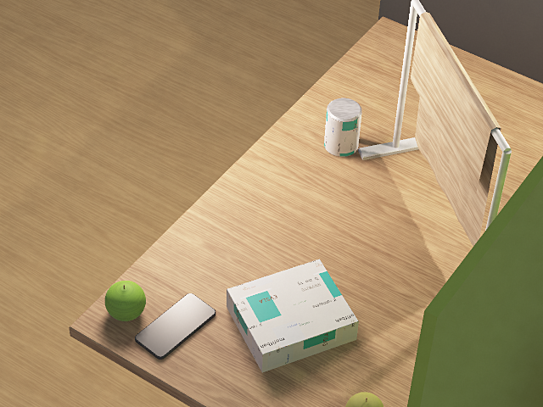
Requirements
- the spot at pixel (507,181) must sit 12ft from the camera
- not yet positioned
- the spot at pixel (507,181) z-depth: 8.8ft
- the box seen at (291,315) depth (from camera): 7.7ft
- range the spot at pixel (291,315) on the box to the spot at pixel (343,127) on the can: 1.6ft
